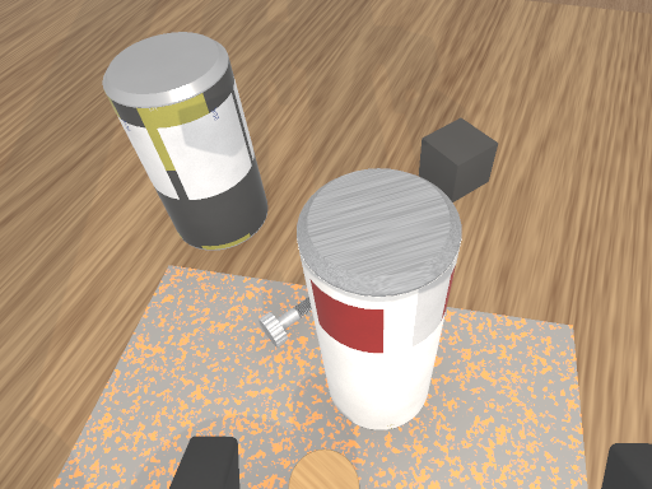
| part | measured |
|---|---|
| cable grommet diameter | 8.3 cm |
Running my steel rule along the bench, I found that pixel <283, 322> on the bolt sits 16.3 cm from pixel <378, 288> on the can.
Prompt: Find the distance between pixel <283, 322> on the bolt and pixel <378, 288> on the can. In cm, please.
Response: 16.3 cm

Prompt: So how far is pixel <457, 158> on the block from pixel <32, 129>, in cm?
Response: Roughly 43.4 cm

